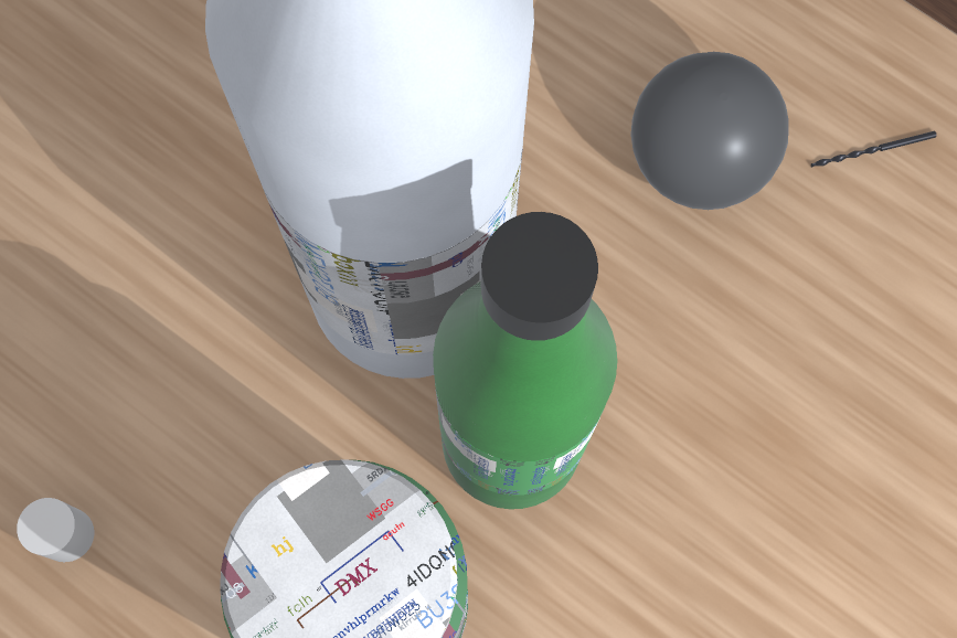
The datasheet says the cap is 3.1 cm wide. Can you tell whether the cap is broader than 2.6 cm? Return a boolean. true
